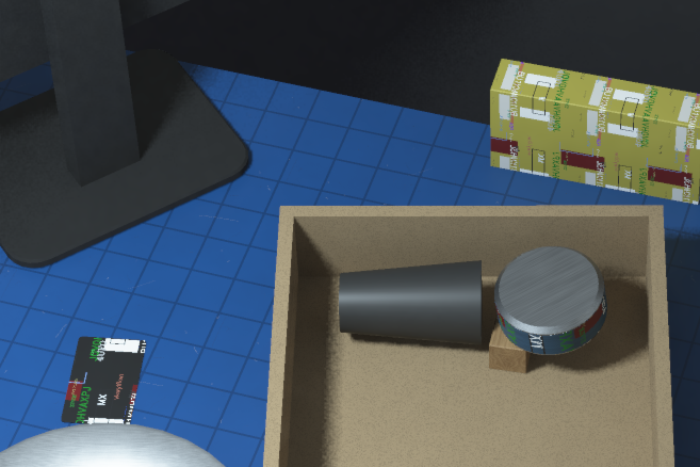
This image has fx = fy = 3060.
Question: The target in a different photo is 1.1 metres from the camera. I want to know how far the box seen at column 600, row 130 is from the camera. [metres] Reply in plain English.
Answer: The camera sees the box seen at column 600, row 130 at a depth of 2.46 metres.

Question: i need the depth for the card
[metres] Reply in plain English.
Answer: The distance between the lens and the card is 2.38 metres.

